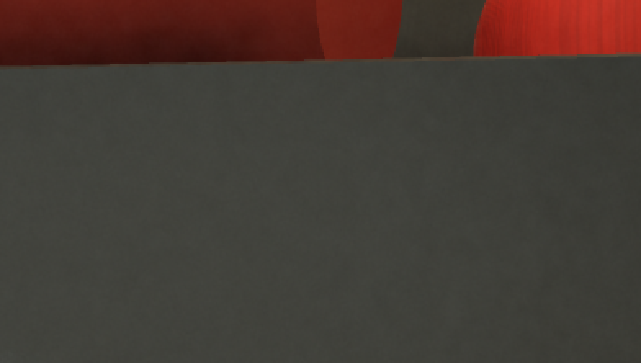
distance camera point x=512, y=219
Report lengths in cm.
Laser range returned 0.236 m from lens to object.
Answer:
23.6 centimeters
